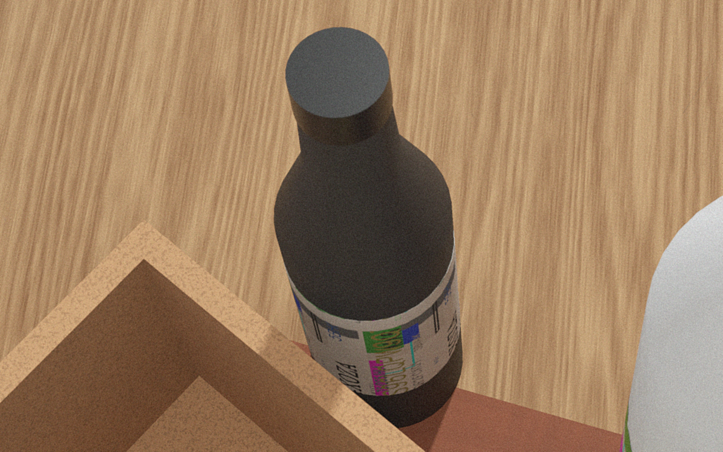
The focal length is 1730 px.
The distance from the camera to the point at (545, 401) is 0.69 m.
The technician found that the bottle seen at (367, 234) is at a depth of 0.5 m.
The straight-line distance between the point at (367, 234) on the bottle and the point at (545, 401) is 0.16 m.
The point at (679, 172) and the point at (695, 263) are 0.272 m apart.
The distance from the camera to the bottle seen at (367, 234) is 0.5 m.
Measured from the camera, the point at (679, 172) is 0.668 m away.
